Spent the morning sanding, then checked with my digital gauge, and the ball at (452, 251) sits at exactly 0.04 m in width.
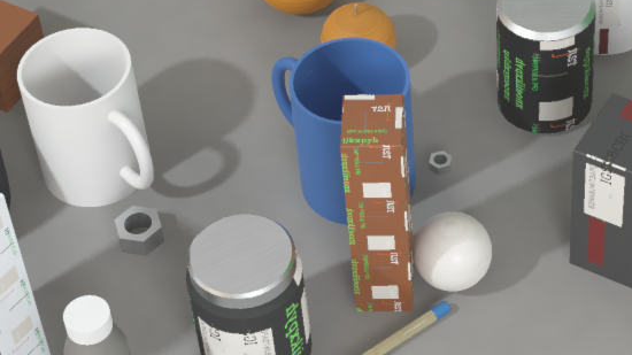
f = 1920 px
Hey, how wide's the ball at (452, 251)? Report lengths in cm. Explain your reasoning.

Real span ≈ 4.0 cm (from the question)
No estimate is needed, so the answer is 4.0 cm.
